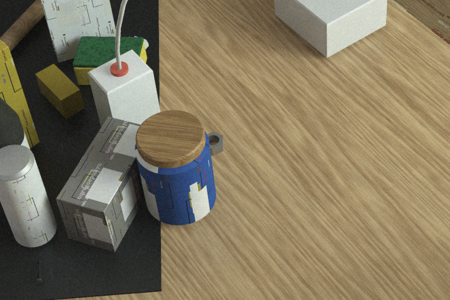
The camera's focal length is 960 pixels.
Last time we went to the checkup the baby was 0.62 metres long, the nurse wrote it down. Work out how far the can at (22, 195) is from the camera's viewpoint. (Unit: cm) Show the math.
Real span ≈ 5.1 cm
Edges: (1, 203), (44, 188)
Span in the image = √((44 - 1)² + (203 - 188)²) = 46 px
Depth = focal length · real span / span in the image = 960 · 5.1 / 46 = 106.4 cm
